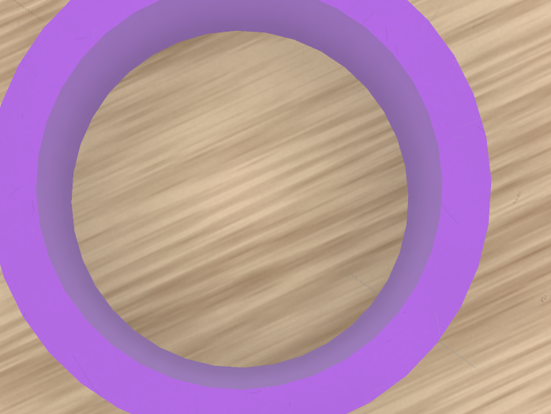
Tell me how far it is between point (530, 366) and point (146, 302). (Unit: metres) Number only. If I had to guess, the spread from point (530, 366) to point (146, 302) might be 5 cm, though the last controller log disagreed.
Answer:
0.088
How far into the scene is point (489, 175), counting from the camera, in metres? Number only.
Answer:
0.234
